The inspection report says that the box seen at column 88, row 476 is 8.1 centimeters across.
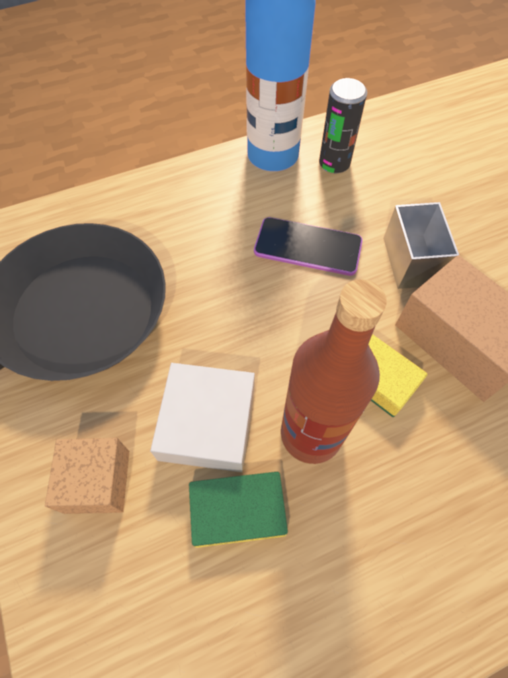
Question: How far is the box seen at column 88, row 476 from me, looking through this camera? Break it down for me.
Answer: Physical size ≈ 8.1 cm (given)
Endpoints: (50, 471), (126, 479)
Apparent size = √((126 - 50)² + (479 - 471)²) = 76 px
Focal length ≈ 470 px
Depth = focal length · physical size / apparent size = 470 · 8.1 / 76 = 50.1 cm
